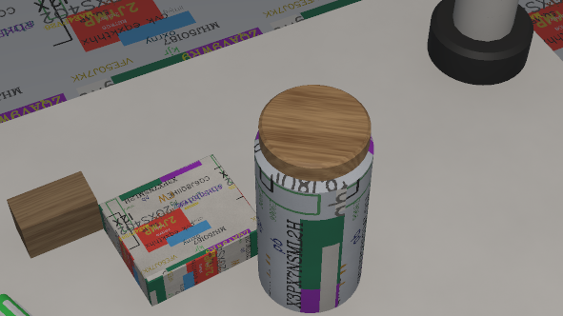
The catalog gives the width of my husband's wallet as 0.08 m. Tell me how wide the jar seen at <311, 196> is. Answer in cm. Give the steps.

Distance from the camera ≈ 60.8 cm
Edges: (256, 198), (368, 198)
Size in pixels = 368 - 256 = 112 px
Focal length ≈ 1040 px
Real size = distance from the camera × size in pixels / focal length = 60.8 × 112 / 1040 = 6.5 cm
